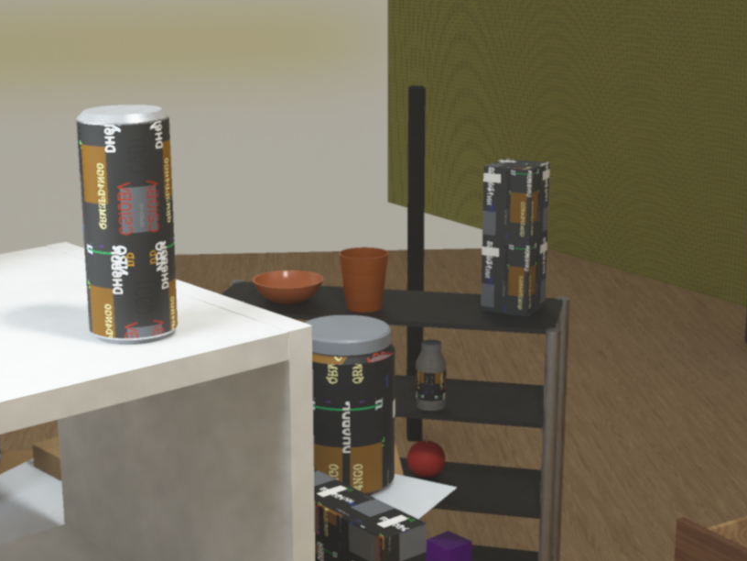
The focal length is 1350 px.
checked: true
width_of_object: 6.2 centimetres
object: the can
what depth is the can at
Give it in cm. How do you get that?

Physical size ≈ 6.2 cm (your figure)
Edges: (82, 227), (173, 222)
Size in pixels = √((173 − 82)² + (227 − 222)²) = 91 px
Depth = focal length × physical size / size in pixels = 1350 × 6.2 / 91 = 92.0 cm
